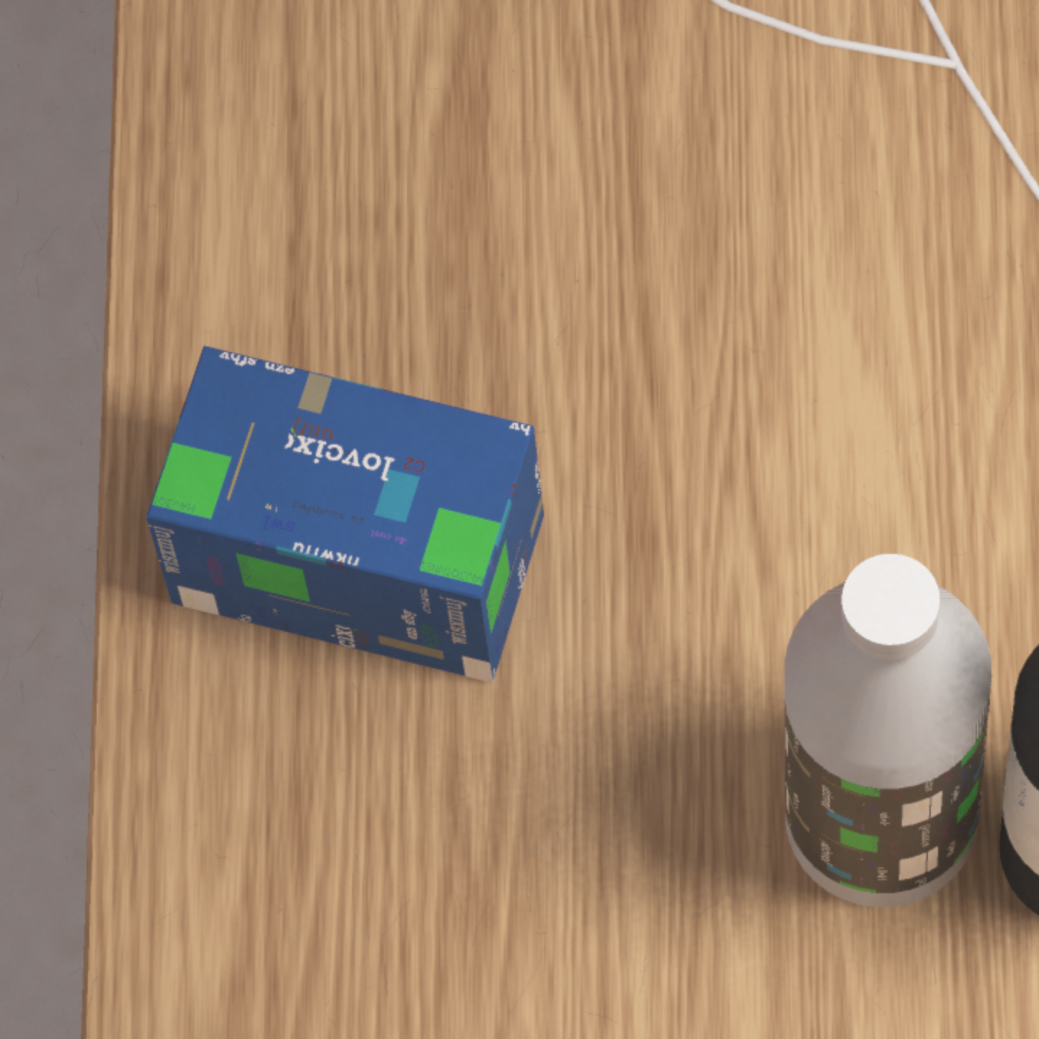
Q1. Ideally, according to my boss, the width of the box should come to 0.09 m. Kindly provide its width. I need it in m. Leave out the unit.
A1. 0.13

